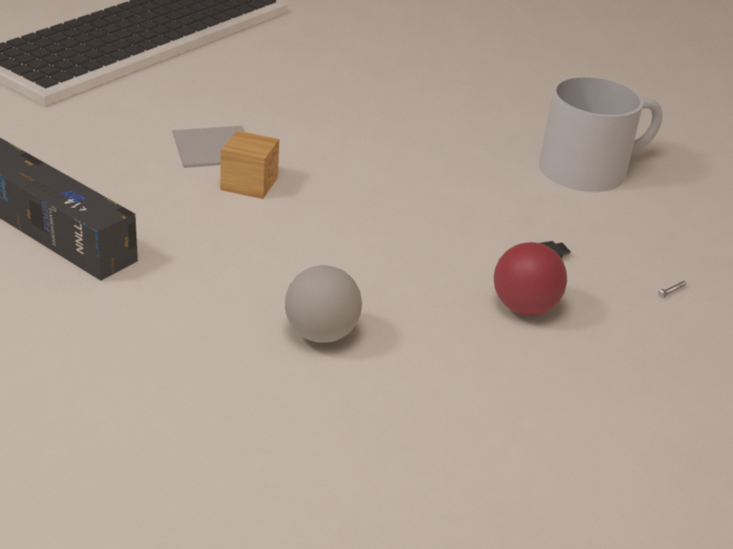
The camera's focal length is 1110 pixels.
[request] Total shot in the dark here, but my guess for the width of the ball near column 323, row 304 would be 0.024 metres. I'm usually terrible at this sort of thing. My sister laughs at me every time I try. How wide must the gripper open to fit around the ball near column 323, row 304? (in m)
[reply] 0.055 metres
